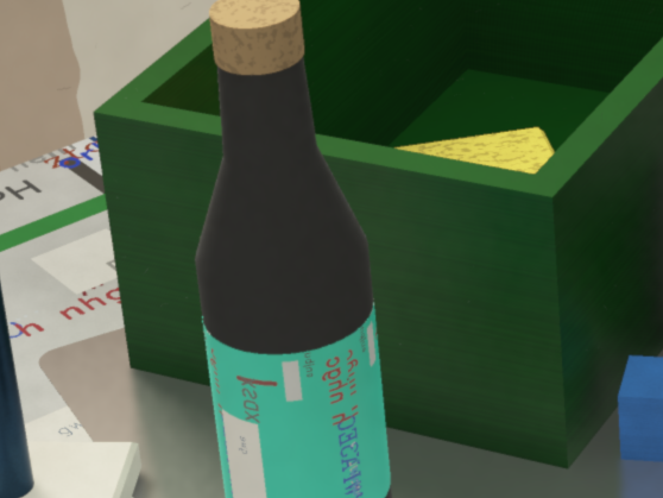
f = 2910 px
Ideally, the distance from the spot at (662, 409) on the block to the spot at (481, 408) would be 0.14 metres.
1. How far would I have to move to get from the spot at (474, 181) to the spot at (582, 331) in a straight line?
0.078 metres
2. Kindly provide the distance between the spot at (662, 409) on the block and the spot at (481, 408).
0.071 metres
